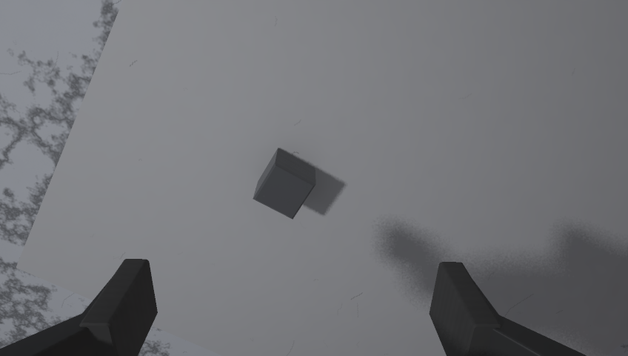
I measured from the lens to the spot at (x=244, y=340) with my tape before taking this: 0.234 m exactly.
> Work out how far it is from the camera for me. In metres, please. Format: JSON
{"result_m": 0.234}
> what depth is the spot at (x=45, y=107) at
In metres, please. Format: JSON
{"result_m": 0.176}
